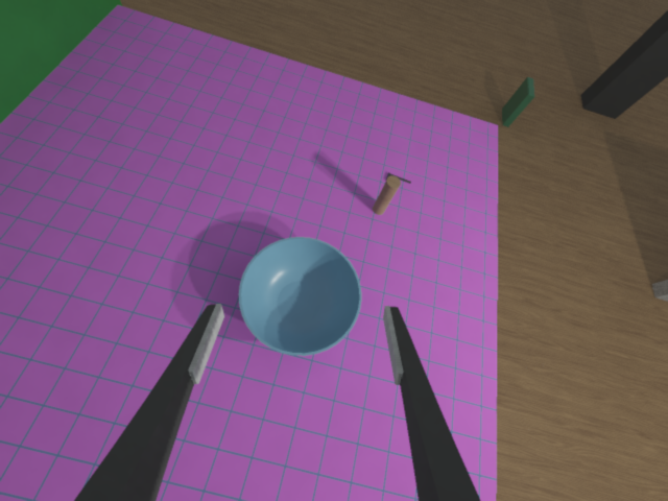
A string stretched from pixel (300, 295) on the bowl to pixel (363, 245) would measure 13.5 cm.
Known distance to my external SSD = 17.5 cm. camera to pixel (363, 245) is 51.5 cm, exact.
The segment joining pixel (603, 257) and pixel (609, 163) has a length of 67 cm.
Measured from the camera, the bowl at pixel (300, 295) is 46 cm away.
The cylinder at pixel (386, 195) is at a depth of 49.2 cm.
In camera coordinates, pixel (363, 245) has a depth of 51.5 cm.
